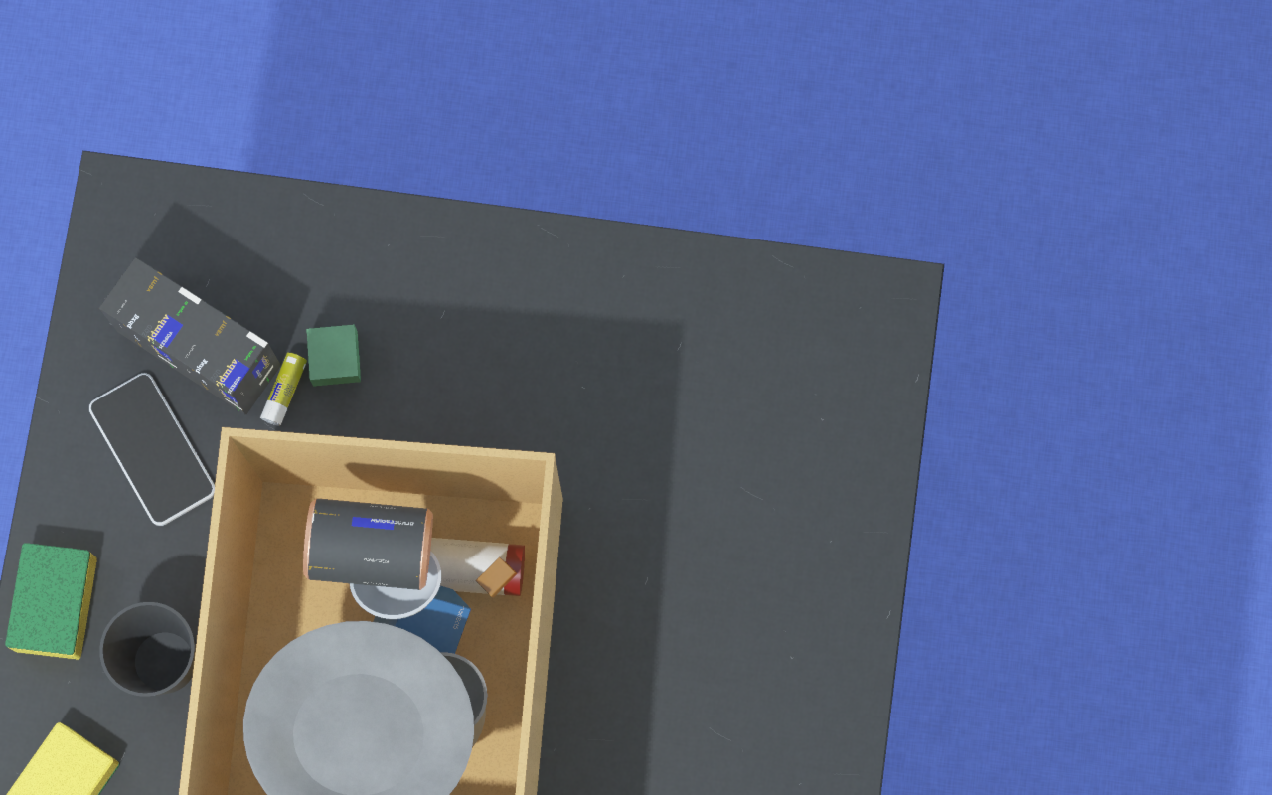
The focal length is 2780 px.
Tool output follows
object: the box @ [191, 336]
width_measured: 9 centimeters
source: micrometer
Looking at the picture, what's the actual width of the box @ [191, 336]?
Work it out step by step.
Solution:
Real span = 9.0 cm (from the question)
No estimate is needed, so the answer is 9.0 cm.
